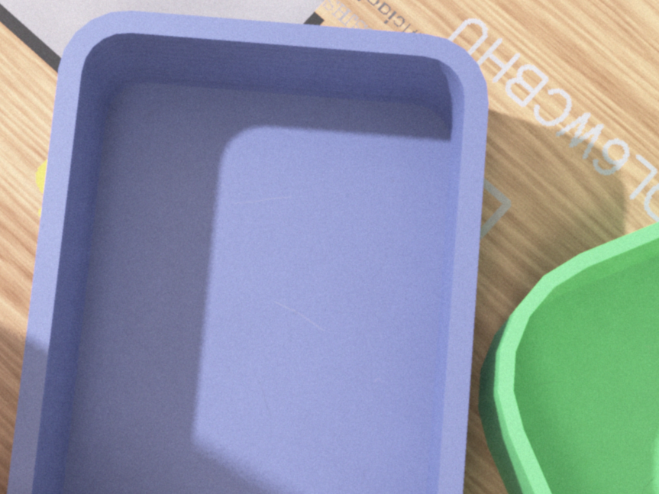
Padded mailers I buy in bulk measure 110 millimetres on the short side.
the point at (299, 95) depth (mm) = 428
